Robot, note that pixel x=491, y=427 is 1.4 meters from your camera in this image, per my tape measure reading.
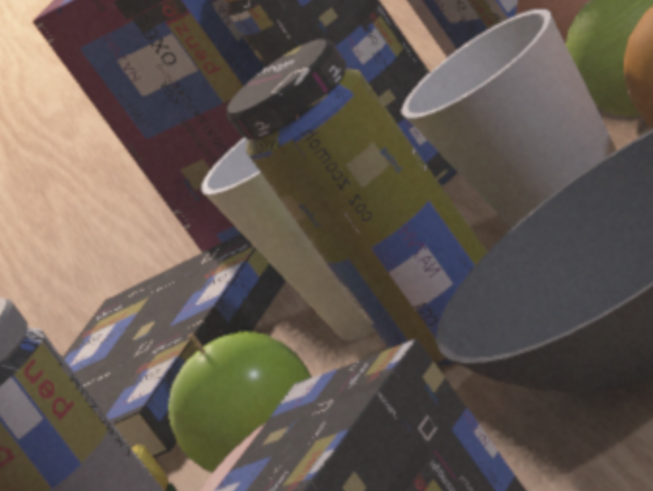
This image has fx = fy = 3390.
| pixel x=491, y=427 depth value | 1.4 meters |
